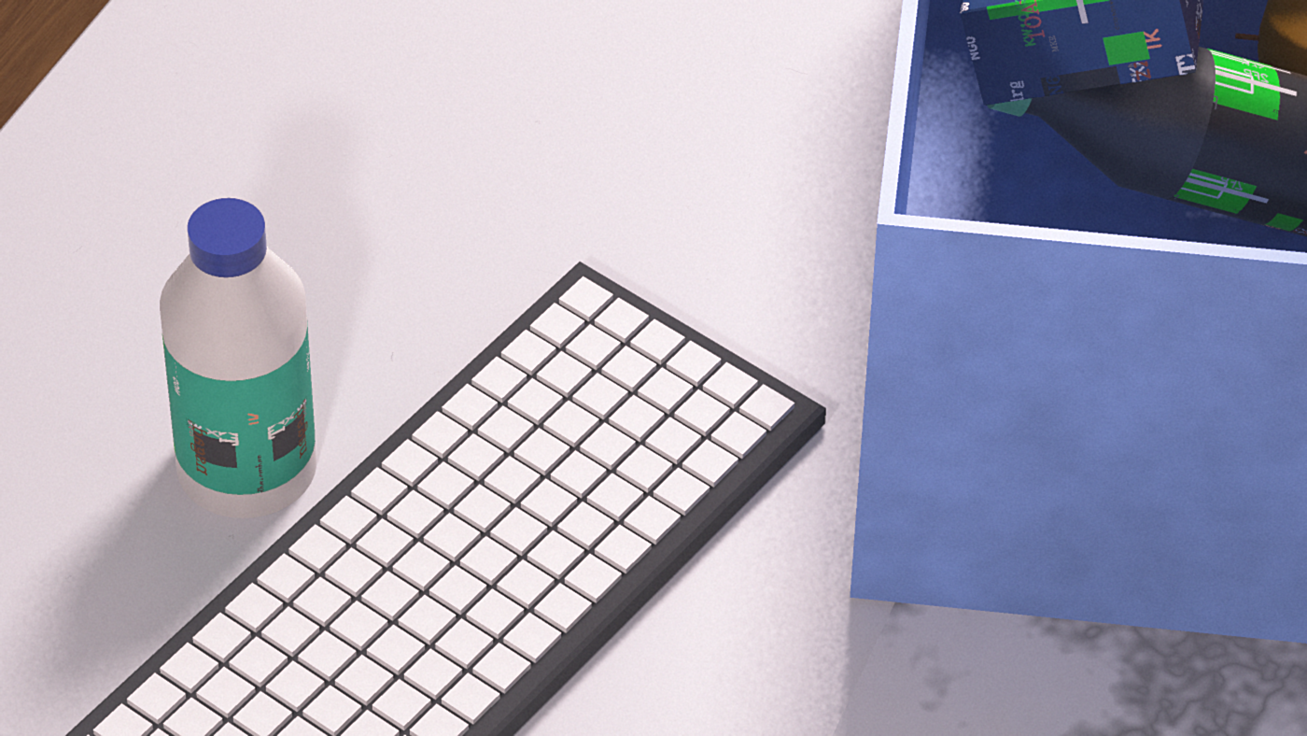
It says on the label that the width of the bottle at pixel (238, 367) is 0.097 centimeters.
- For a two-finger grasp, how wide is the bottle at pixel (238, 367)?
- Roughly 6 centimeters. The 0.097 centimeters figure must have the wrong number or unit.
